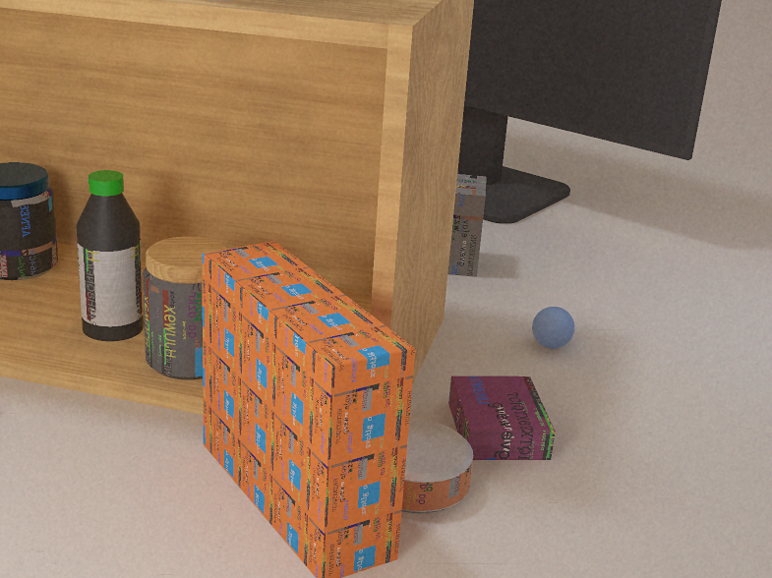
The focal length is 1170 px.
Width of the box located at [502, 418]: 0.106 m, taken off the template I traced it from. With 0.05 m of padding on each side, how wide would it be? 0.206 m
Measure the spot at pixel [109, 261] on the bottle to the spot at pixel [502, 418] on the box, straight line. 0.506 m
